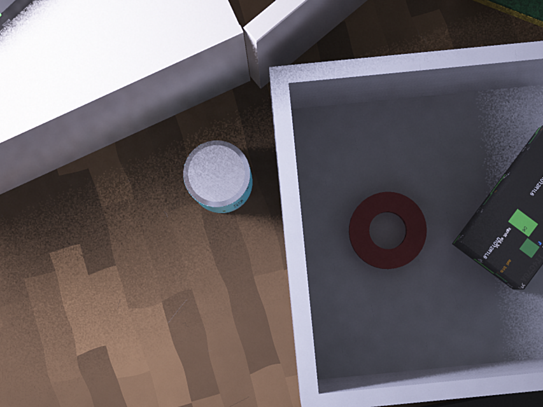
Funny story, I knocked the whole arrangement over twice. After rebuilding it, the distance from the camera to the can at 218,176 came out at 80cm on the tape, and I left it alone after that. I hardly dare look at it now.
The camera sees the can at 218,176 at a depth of 80cm.
